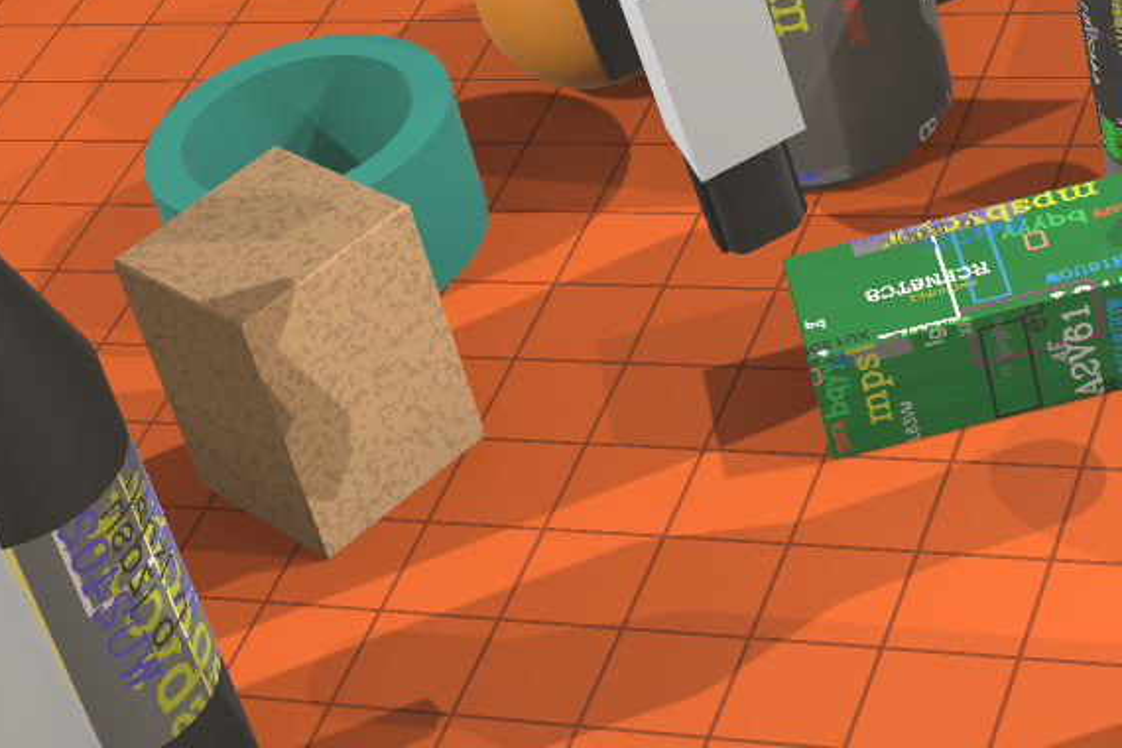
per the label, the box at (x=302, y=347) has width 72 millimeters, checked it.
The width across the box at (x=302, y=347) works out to 72 millimeters.
